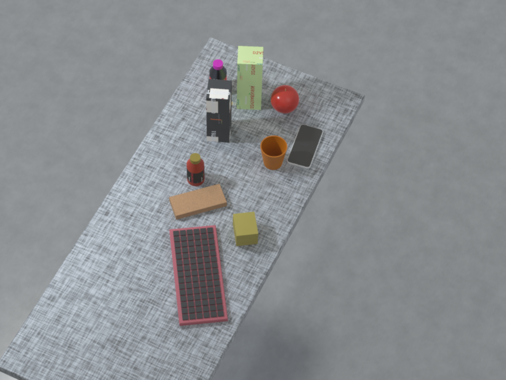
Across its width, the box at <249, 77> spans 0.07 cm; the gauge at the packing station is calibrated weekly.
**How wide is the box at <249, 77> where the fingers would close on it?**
That 0.07 cm doesn't fit this picture. I'd estimate 0.07 metres.

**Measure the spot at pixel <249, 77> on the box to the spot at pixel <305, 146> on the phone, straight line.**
approx 0.26 metres

